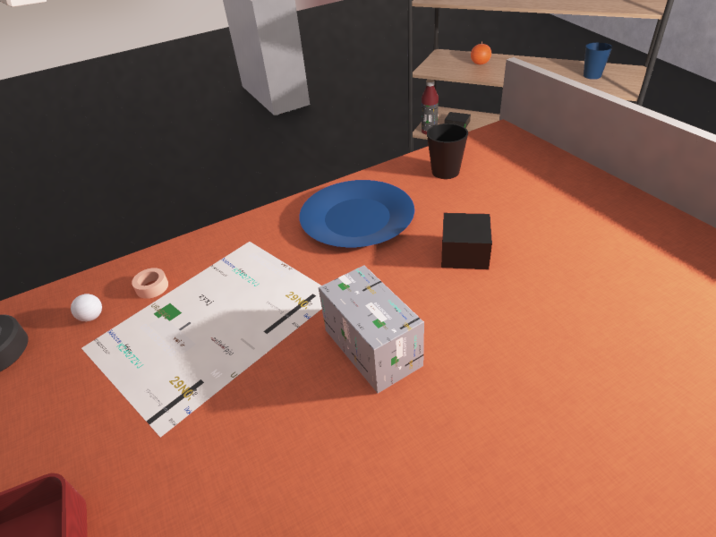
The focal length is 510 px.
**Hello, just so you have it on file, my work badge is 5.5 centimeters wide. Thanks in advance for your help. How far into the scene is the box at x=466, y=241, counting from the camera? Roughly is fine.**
Approx. 73 centimeters

